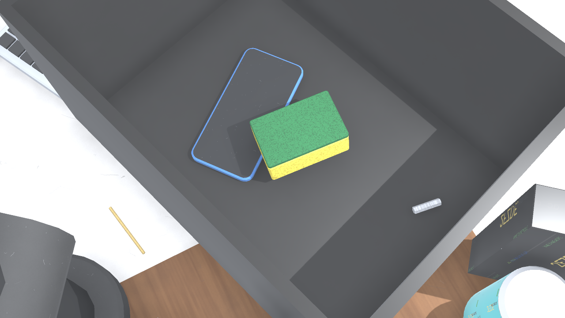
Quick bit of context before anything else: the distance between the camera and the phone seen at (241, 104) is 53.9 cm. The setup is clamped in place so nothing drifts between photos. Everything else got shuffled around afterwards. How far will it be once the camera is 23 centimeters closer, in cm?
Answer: 30.9
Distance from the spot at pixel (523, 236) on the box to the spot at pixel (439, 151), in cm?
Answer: 15.5
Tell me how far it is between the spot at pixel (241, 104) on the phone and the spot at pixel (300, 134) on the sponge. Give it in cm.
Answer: 7.3
